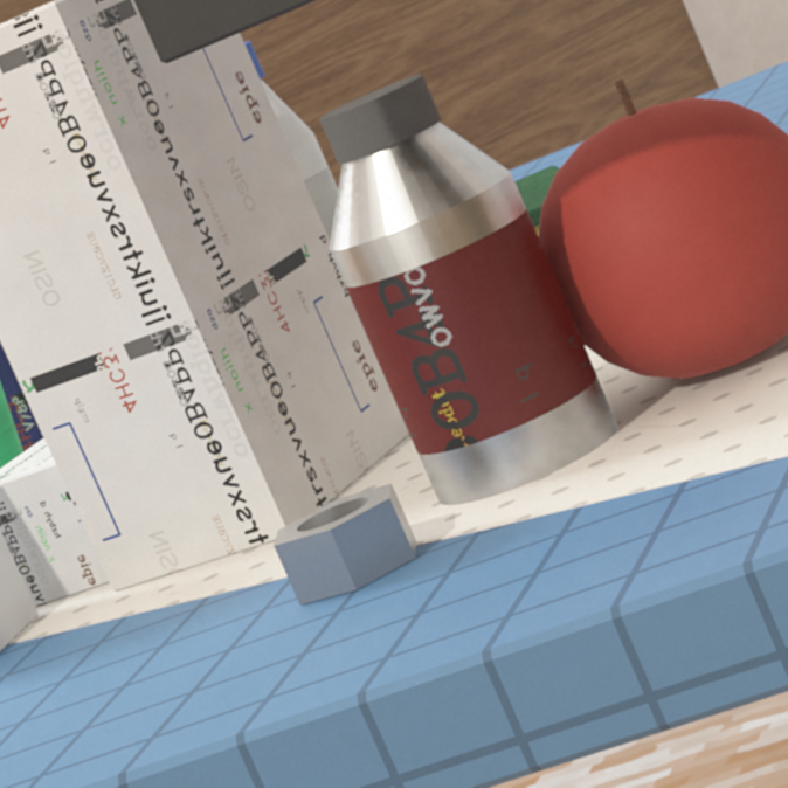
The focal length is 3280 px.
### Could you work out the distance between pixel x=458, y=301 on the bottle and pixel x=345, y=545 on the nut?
Around 0.076m

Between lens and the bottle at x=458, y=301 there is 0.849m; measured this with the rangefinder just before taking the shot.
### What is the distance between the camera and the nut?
Around 0.817m

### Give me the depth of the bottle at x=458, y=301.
0.849m

